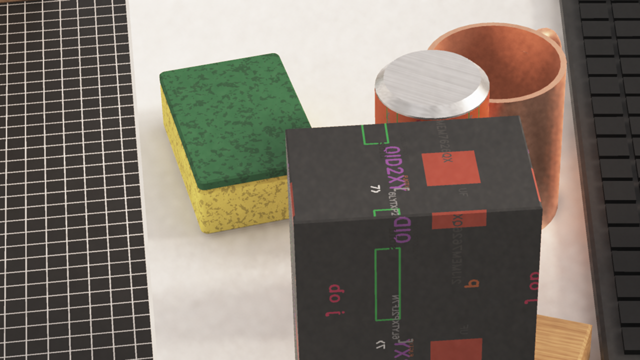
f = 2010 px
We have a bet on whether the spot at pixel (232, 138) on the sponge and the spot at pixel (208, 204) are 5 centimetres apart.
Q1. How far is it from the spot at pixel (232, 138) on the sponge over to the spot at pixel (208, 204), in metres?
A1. Close to 0.042 m.

